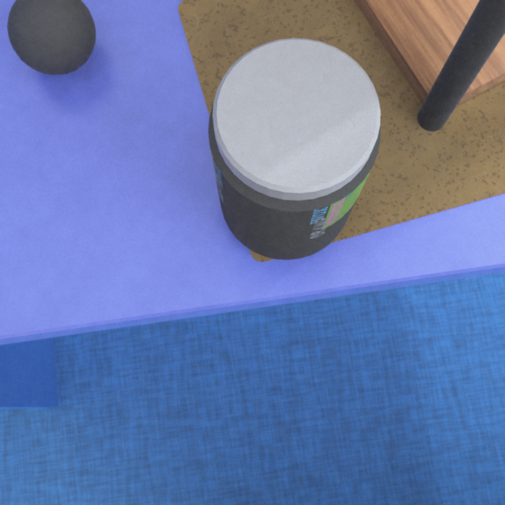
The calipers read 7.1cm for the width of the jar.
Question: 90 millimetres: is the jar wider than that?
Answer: No

